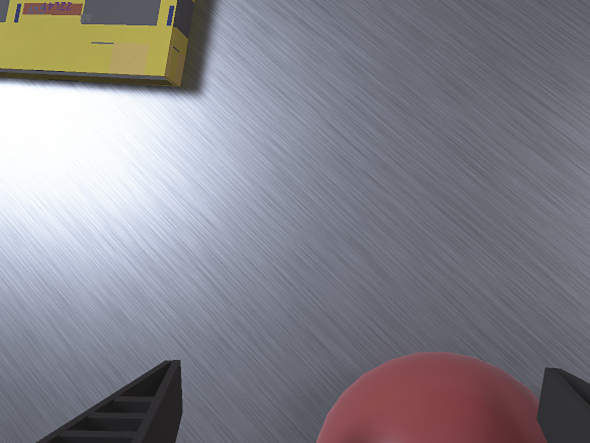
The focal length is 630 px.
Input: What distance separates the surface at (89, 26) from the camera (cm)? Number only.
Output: 24
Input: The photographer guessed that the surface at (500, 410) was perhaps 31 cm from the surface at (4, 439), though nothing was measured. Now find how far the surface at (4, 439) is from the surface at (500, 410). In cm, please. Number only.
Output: 19
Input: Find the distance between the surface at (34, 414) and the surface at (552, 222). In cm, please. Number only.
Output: 19
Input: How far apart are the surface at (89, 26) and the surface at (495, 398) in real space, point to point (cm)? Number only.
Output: 19
